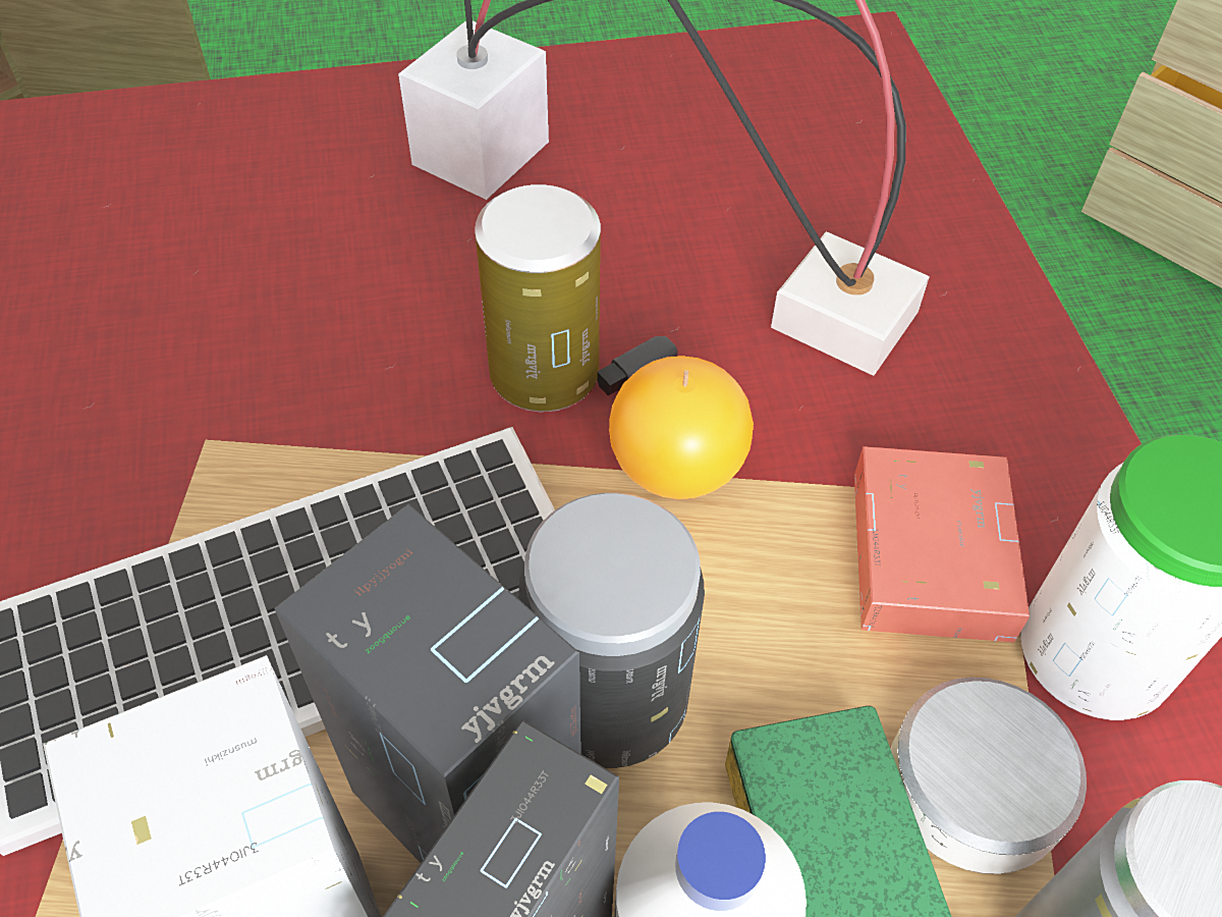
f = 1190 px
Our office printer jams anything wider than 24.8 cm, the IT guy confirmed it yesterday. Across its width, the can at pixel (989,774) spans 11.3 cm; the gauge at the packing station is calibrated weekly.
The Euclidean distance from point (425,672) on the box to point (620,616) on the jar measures 13.2 cm.
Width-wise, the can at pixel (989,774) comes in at 11.3 cm.
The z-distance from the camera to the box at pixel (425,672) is 55.5 cm.
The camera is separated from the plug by 96 cm.
